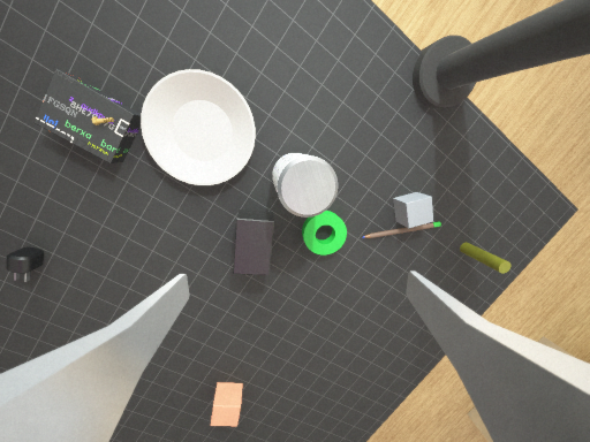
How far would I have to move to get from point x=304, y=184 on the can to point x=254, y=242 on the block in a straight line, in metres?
0.126 meters
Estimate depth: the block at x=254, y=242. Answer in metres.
0.354 meters
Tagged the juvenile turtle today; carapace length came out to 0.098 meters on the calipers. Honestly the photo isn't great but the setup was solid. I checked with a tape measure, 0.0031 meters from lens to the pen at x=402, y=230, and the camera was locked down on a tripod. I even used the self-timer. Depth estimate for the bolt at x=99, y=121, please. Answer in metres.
0.302 meters
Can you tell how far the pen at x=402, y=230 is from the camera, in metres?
Roughly 0.429 meters. The 0.0031 meters figure must have the wrong number or unit.
